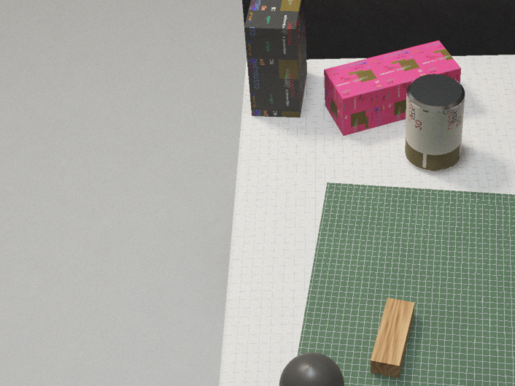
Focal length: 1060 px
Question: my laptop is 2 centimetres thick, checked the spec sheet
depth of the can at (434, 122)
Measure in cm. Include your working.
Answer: Actual size ≈ 12.6 cm
Edges: (433, 171), (436, 74)
Apparent size = √((436 − 433)² + (171 − 74)²) = 97 px
Distance = focal length × actual size ÷ apparent size = 1060 × 12.6 ÷ 97 = 137.7 cm
